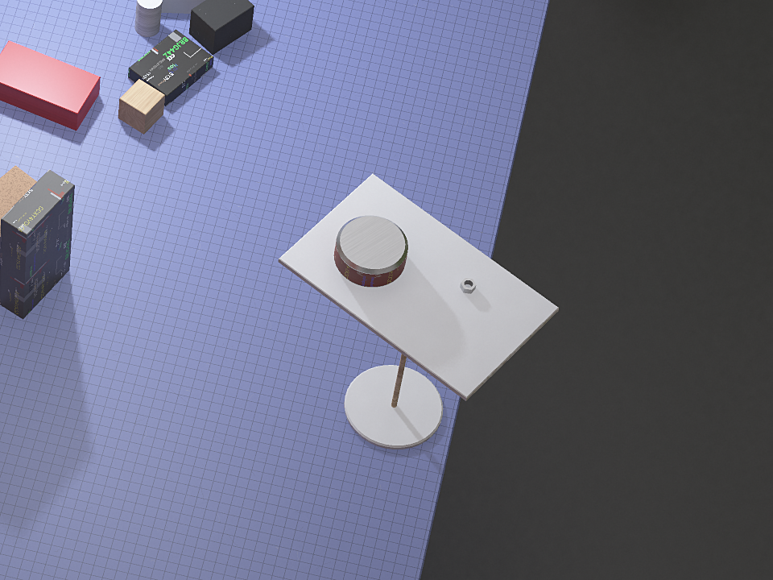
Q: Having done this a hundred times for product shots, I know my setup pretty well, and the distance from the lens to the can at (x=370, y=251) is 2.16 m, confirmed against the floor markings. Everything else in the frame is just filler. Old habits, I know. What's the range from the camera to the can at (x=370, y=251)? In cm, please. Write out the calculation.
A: Depth = 216.0 cm, as given
No estimate is needed, so the answer is 216.0 cm.
